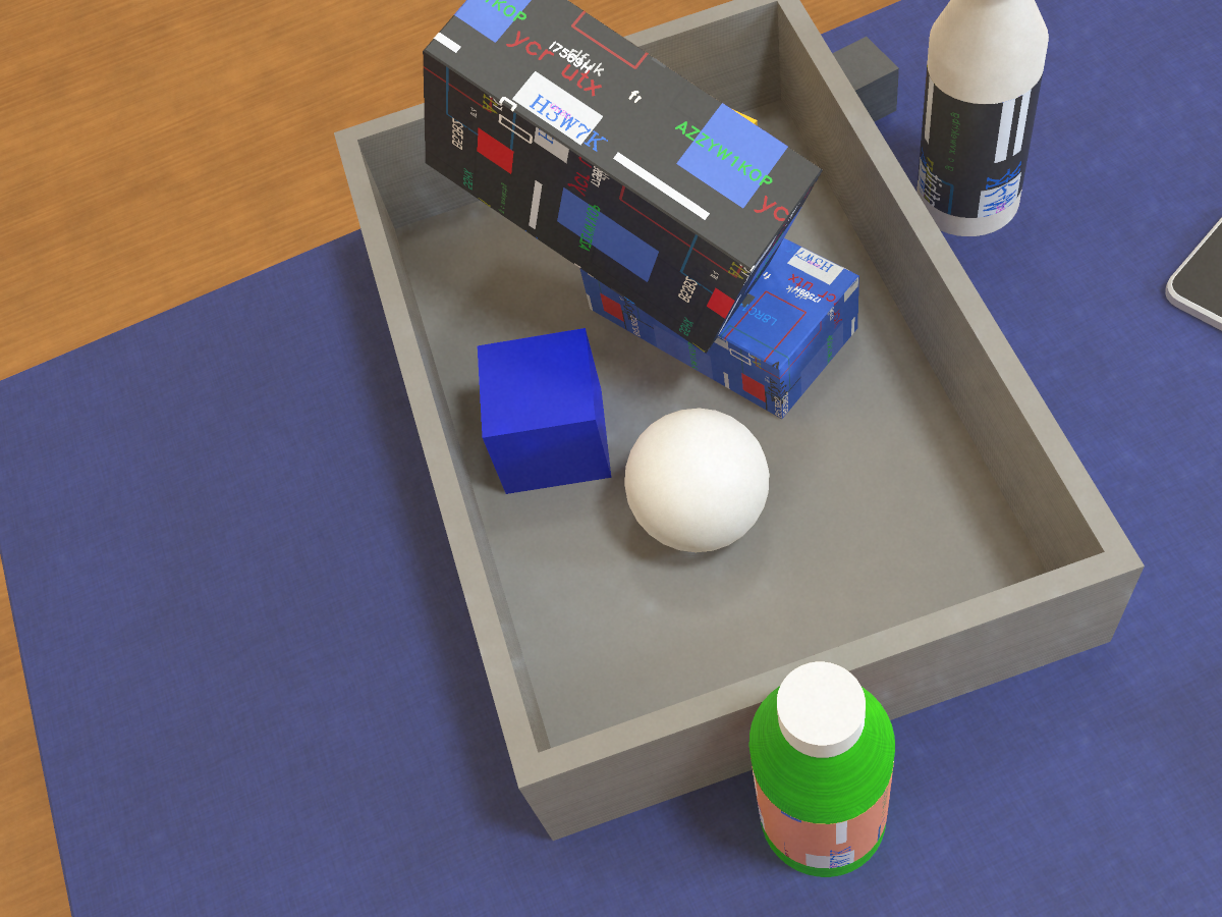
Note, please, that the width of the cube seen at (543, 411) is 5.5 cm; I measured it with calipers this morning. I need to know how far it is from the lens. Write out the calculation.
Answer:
Actual span = 5.5 cm (from the question)
Endpoints: (482, 421), (602, 402)
Span in the image = sqrt((602 - 482)**2 + (421 - 402)**2) = 121 px
Focal length ~ 1330 px
Depth = focal length * actual span / span in the image = 1330 * 5.5 / 121 = 60.5 cm
